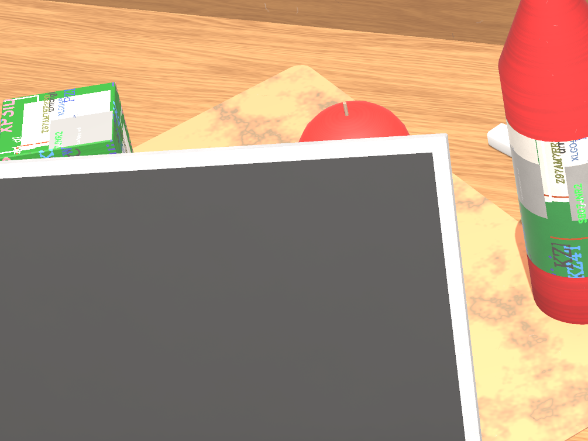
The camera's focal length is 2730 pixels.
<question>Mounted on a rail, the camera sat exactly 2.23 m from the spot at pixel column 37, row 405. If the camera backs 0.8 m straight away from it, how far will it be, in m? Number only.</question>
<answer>3.03</answer>
